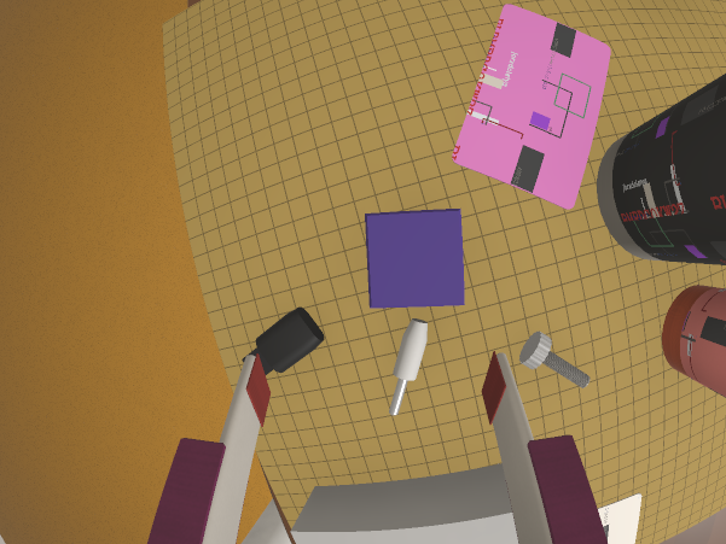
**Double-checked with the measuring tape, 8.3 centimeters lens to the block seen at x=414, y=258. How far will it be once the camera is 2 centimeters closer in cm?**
6.3 centimeters

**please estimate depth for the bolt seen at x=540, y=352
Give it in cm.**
9 centimeters

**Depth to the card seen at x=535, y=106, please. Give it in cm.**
9.5 centimeters

